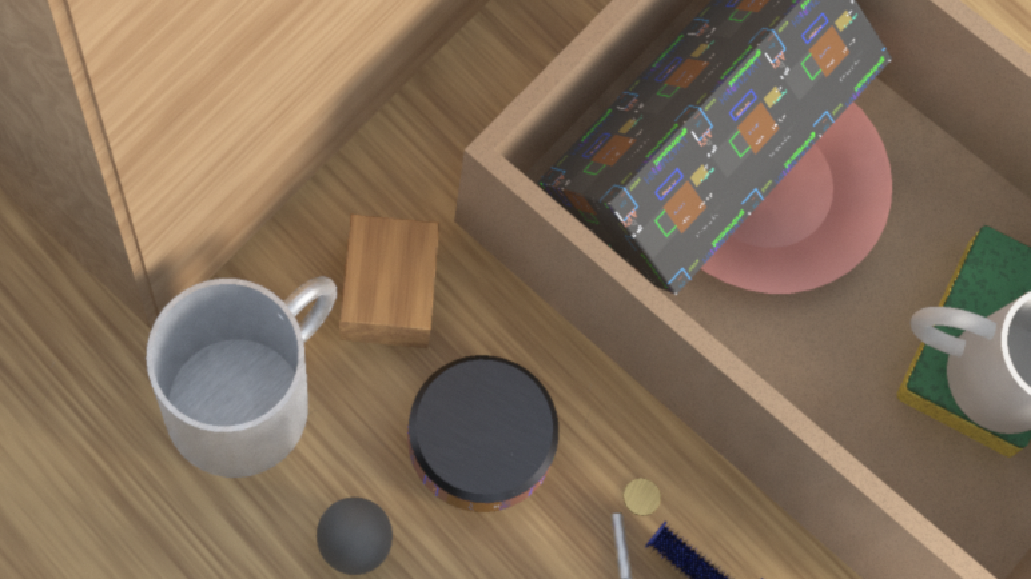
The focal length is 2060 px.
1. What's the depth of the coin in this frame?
Around 117.6 cm.
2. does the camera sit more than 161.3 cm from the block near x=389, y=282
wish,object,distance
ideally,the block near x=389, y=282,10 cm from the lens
nope
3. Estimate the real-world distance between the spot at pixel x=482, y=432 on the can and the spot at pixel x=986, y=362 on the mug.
Somewhere around 27.6 cm.
